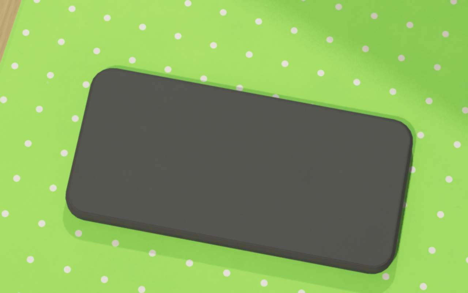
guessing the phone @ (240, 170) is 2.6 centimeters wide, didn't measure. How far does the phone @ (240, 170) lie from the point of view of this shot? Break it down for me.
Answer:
Real span ≈ 7.0 cm
Edges: (225, 246), (254, 93)
Apparent span = √((254 - 225)² + (246 - 93)²) = 156 px
Focal length ≈ 1610 px
Distance = focal length · real span / apparent span = 1610 · 7.0 / 156 = 72.2 cm
